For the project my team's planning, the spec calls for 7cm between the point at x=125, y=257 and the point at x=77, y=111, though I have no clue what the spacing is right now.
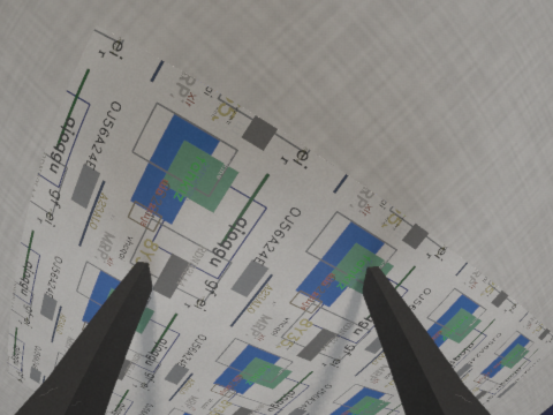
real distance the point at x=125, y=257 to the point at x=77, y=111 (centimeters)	6
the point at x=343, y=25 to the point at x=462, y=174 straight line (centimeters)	7
